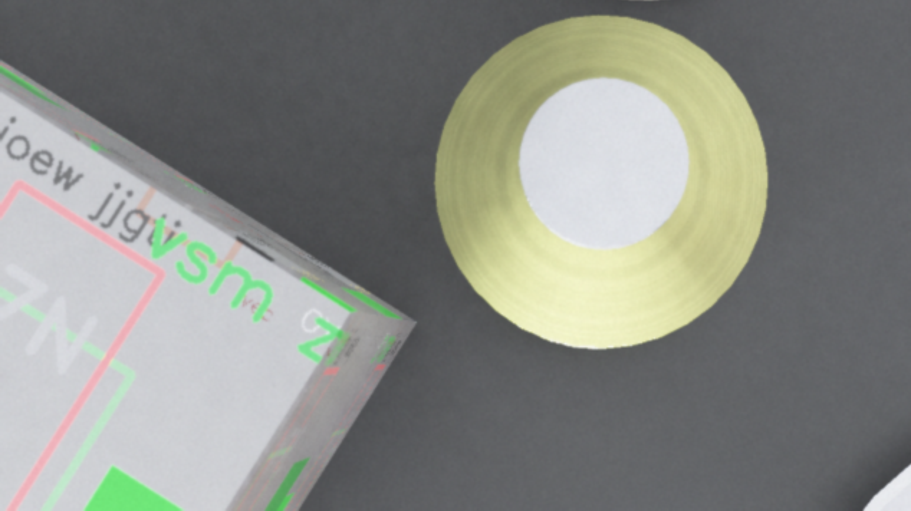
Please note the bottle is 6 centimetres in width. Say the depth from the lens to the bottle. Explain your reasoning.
Real size ≈ 6.0 cm, as given
Edge pixels: (452, 255), (748, 107)
Size in the image = √((748 − 452)² + (255 − 107)²) = 331 px
Focal length ≈ 3120 px
Depth = focal length × real size / size in the image = 3120 × 6.0 / 331 = 56.6 cm
